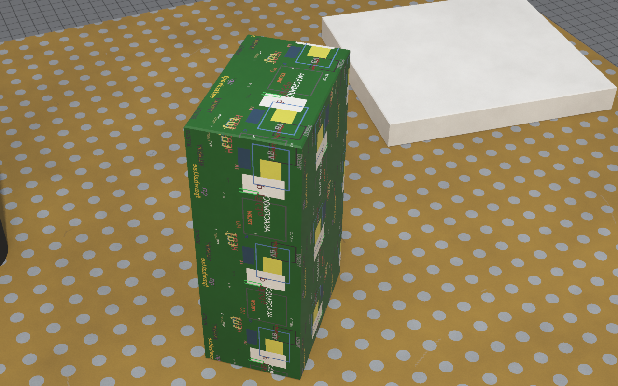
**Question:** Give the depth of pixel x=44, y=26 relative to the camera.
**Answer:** 84.7 inches

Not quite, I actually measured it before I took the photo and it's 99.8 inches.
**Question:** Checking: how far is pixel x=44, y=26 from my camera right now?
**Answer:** 99.8 inches

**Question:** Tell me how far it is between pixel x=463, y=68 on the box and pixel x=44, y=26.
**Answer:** 75.3 inches

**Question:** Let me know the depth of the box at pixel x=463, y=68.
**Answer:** 35 inches

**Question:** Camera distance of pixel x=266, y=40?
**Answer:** 22.8 inches

